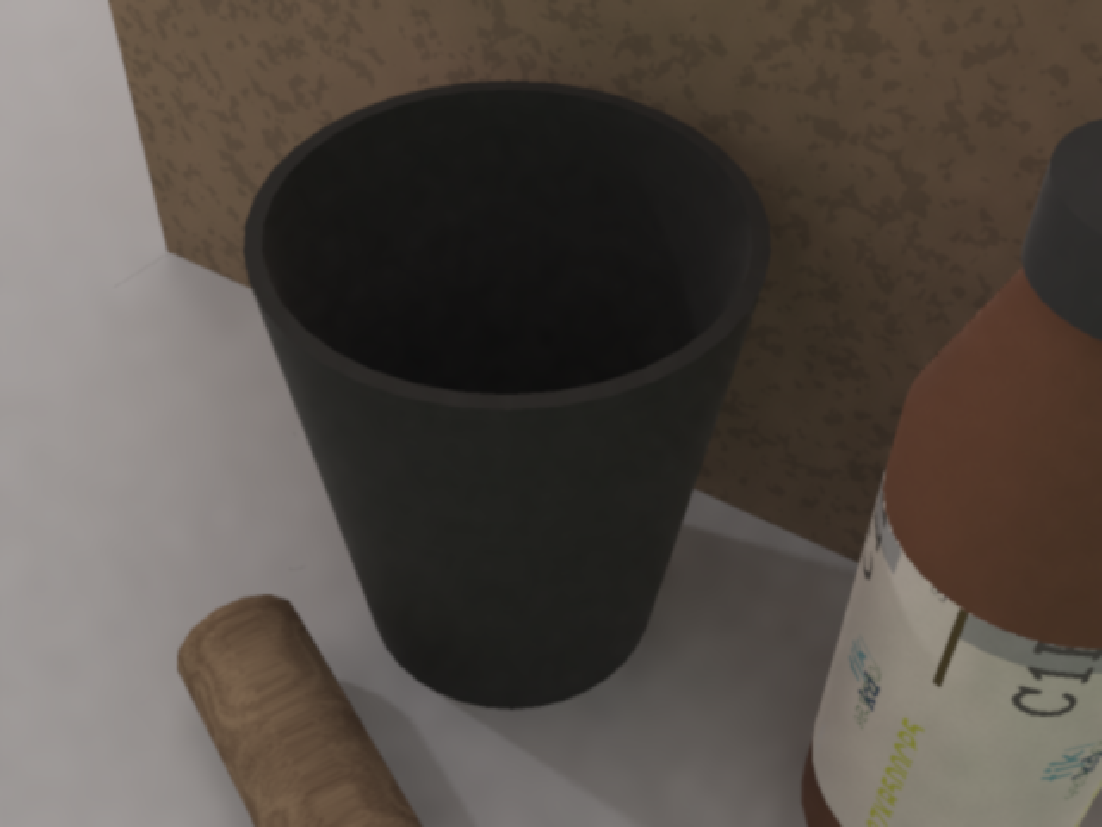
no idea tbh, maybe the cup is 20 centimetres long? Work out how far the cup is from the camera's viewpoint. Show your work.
Physical span ≈ 11.0 cm
Opposite edges: (447, 85), (646, 625)
Span in pixels = √((646 − 447)² + (625 − 85)²) = 576 px
Focal length ≈ 1390 px
Depth = focal length × physical span / span in pixels = 1390 × 11.0 / 576 = 26.5 cm
